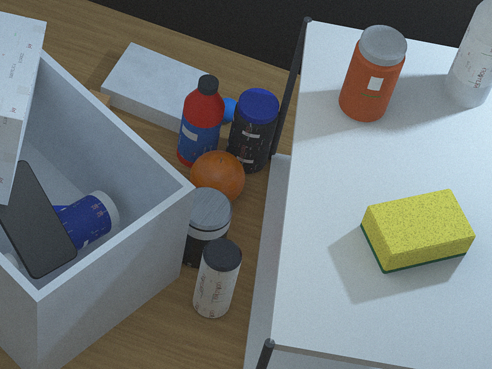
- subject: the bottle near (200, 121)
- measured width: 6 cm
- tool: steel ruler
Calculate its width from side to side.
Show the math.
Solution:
Physical size ~ 6.0 cm, as given
So the width is 6.0 cm.
